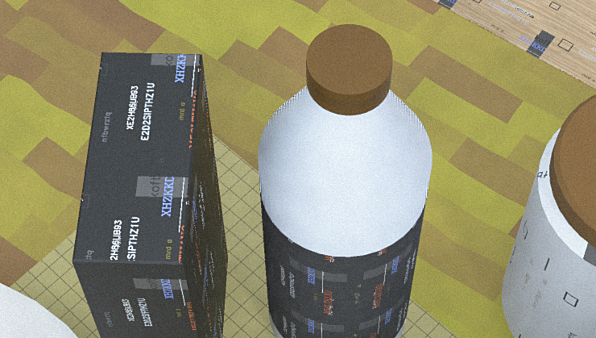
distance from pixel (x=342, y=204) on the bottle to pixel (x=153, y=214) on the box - 3 inches
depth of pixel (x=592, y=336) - 21 inches
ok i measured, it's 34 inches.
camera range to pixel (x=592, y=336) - 34 inches
